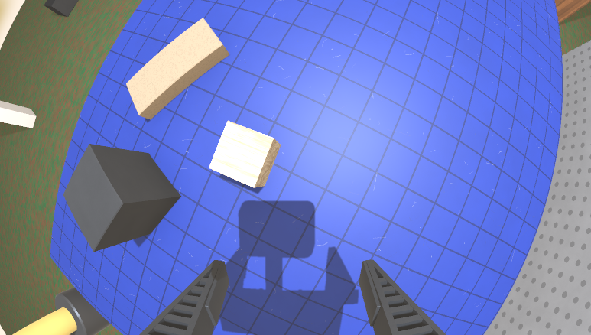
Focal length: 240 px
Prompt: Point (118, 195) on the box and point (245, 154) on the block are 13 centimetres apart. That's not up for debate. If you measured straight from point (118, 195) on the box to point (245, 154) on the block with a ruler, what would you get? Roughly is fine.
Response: 13 centimetres

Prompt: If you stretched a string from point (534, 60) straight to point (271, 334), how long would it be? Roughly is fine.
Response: ~62 centimetres

